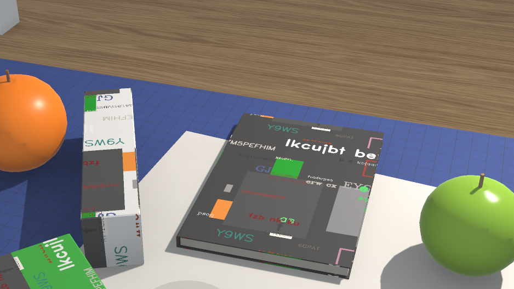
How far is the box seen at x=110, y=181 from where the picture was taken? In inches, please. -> ~23.4 inches
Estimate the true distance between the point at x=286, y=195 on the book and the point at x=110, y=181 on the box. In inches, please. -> ~5.5 inches
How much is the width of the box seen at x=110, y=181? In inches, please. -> ~1.6 inches
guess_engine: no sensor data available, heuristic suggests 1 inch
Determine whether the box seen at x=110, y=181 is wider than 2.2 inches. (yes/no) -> No
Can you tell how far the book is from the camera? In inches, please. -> ~25.1 inches
